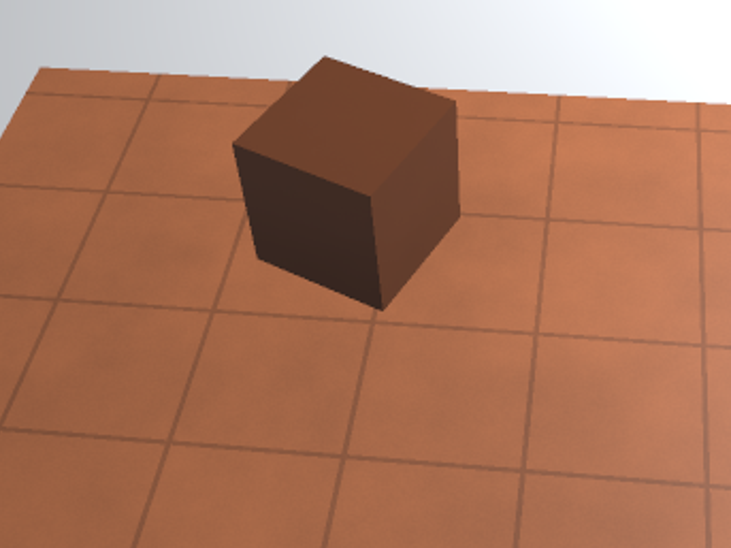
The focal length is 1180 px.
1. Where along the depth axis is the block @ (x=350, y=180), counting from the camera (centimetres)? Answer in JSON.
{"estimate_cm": 33.9}
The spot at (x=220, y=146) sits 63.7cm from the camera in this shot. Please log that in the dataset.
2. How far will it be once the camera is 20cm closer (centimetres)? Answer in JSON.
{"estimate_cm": 43.7}
